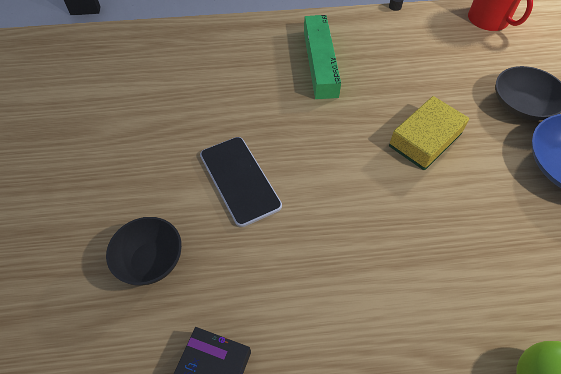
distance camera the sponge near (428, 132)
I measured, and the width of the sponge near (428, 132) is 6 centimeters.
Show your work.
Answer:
Actual size = 6.0 cm, as given
Edges: (411, 114), (446, 149)
Size in pixels = sqrt((446 - 411)^2 + (149 - 114)^2) = 49 px
Focal length: about 450 px
Depth = focal length * actual size / size in pixels = 450 * 6.0 / 49 = 55.1 cm
